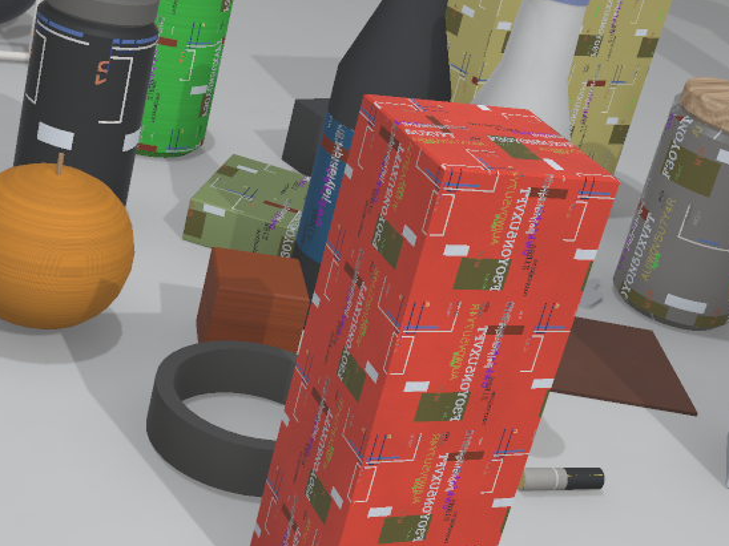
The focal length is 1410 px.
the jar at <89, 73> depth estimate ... 0.748 metres
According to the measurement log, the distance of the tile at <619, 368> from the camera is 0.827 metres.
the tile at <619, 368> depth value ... 0.827 metres
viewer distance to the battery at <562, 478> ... 0.685 metres
